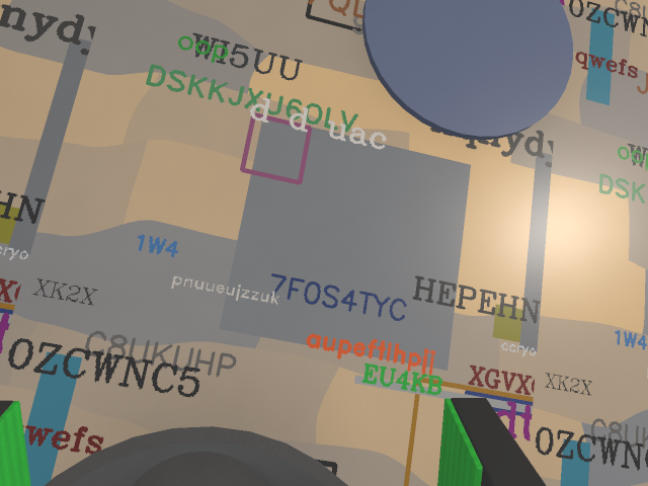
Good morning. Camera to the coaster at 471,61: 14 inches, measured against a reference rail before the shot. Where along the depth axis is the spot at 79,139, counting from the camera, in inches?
approximately 12.1 inches
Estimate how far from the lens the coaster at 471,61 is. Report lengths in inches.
14 inches
